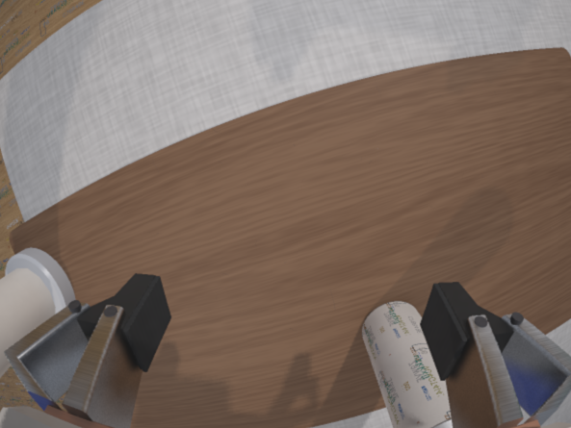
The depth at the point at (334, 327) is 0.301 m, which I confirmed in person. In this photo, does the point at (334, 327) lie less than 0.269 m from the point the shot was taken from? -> no
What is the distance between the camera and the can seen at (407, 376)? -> approx. 0.193 m
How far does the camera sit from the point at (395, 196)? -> approx. 0.267 m
